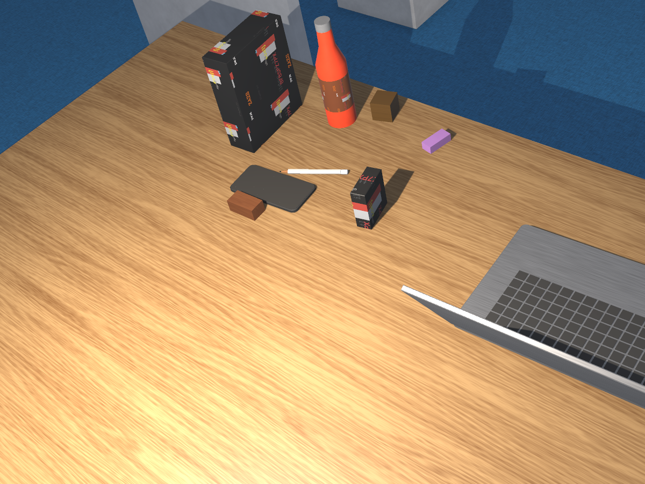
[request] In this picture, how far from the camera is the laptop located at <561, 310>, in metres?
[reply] About 1.32 metres.
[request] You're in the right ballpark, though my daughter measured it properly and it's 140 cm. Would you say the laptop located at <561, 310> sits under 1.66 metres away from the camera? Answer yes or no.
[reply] yes
